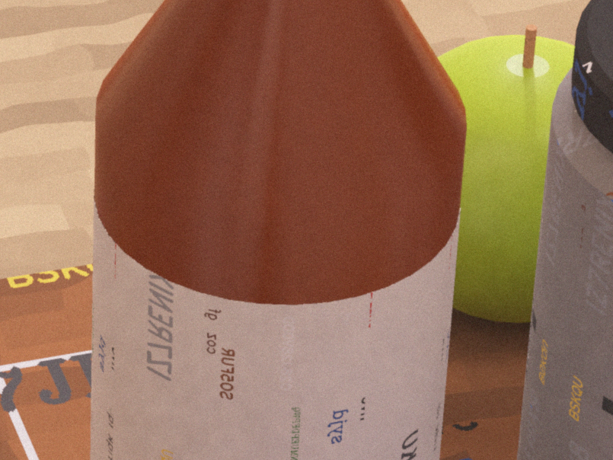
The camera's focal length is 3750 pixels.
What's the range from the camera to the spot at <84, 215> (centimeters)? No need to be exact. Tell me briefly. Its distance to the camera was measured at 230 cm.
That's 230 cm.
